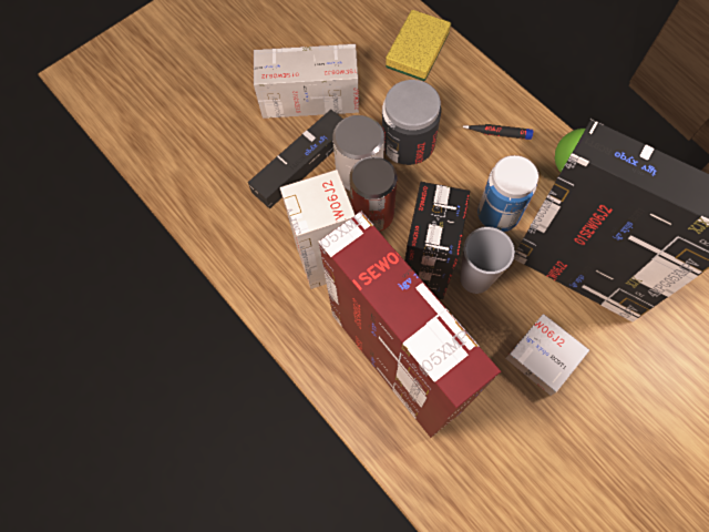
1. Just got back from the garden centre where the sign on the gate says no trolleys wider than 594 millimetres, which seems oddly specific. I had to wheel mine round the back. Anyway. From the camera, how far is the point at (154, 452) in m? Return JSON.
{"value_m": 1.746}
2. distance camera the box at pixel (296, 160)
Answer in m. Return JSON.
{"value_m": 0.978}
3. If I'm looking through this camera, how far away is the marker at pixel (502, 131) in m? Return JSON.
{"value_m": 1.014}
